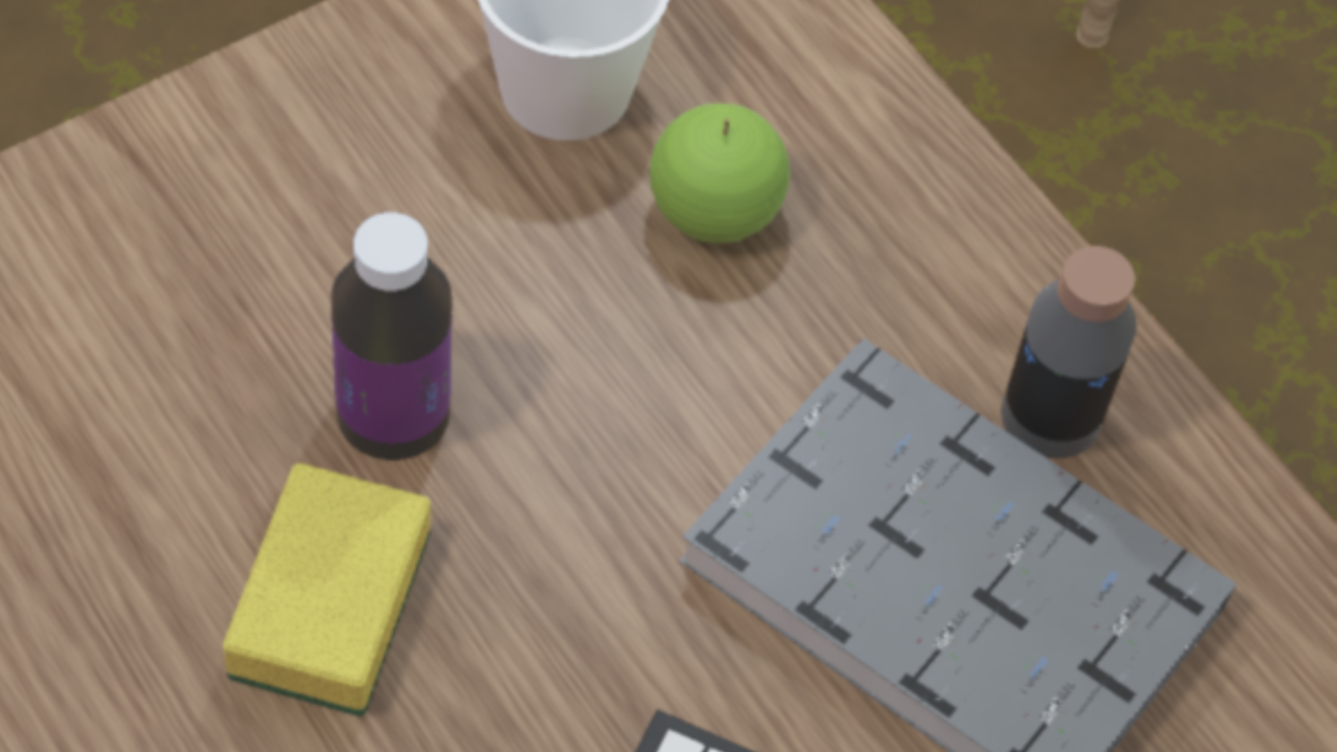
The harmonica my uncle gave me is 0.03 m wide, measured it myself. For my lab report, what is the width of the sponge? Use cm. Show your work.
Depth ≈ 126.8 cm
Opposite edges: (257, 563), (401, 615)
Size in pixels = √((401 − 257)² + (615 − 563)²) = 153 px
Focal length ≈ 2980 px
True size = depth × size in pixels ÷ focal length = 126.8 × 153 ÷ 2980 = 6.5 cm
